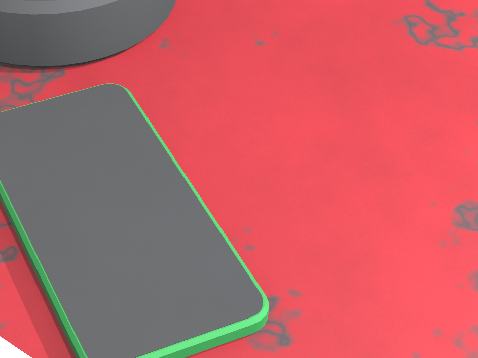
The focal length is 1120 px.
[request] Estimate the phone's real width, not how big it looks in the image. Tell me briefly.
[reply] It's about 69 millimeters across.
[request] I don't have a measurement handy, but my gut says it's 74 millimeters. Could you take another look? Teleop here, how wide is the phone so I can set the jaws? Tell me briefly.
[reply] Probably around 69 millimeters.
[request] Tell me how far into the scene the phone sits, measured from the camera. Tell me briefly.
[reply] 410 millimeters.
